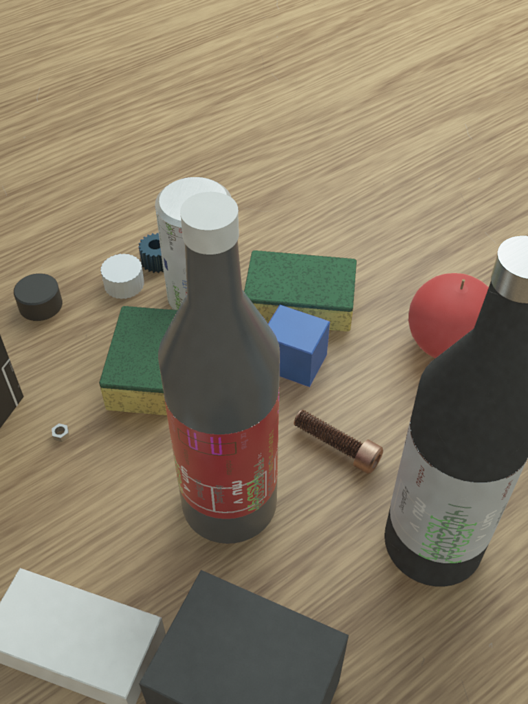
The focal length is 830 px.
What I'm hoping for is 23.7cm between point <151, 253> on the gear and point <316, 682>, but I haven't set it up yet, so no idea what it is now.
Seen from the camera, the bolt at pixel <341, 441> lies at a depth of 67.5cm.
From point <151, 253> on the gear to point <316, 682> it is 45.6cm.
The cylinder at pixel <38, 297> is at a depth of 76.9cm.
